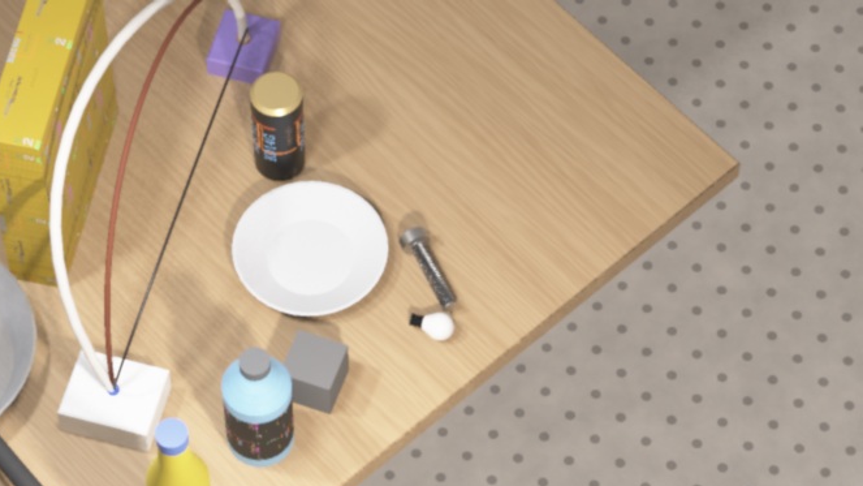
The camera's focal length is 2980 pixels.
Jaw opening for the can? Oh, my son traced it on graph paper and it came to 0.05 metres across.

0.05 metres

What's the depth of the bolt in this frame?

2.94 metres

